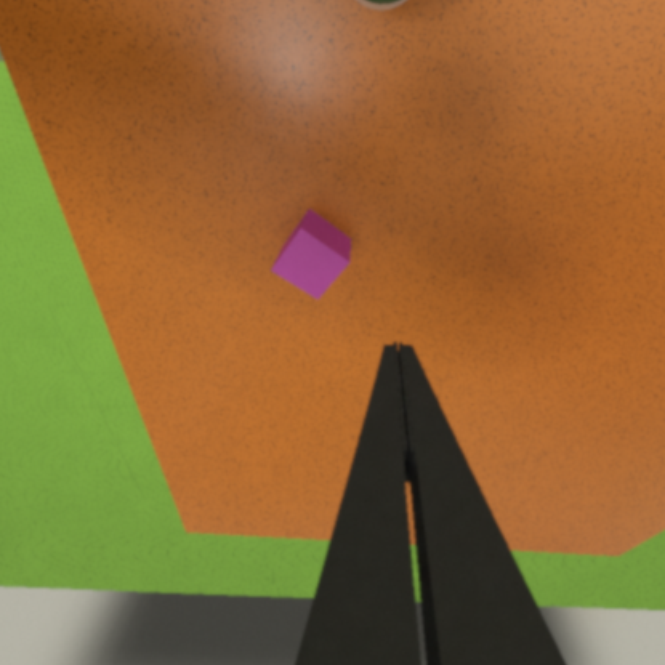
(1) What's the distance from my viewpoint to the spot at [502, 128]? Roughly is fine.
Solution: around 6 in
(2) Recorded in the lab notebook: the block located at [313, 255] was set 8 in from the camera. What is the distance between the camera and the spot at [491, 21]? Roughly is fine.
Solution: around 6 in
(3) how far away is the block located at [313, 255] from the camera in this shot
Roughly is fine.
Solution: 8 in
